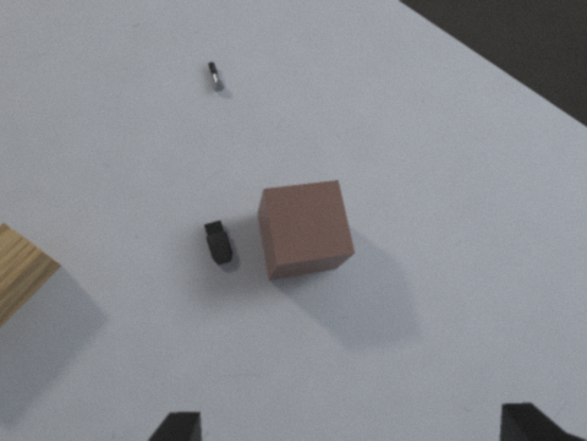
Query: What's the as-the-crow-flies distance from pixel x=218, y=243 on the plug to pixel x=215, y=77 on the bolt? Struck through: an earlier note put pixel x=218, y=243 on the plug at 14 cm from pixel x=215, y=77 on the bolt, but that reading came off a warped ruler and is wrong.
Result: ~15 cm
